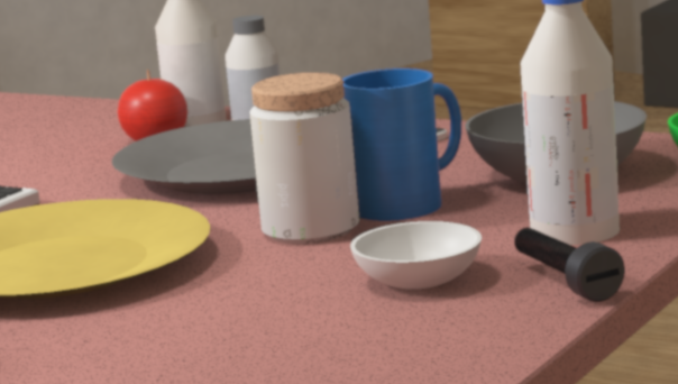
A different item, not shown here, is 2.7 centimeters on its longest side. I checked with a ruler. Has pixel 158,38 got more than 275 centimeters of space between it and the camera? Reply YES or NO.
NO

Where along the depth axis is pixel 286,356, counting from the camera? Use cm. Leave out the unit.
112.3

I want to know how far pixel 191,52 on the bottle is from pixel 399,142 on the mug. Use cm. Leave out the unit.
40.9

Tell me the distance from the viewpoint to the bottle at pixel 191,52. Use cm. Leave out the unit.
172.3

